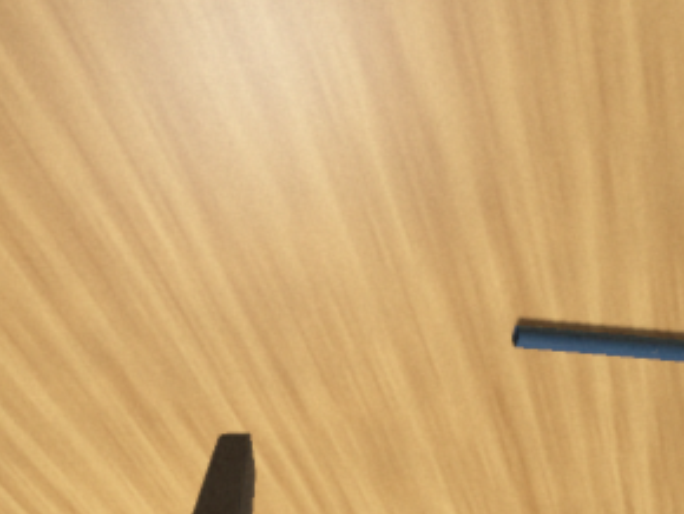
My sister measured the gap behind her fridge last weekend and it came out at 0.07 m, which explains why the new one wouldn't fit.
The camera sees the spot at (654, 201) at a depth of 0.22 m.
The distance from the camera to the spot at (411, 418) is 0.26 m.
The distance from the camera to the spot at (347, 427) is 0.26 m.
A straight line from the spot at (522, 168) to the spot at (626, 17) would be 0.04 m long.
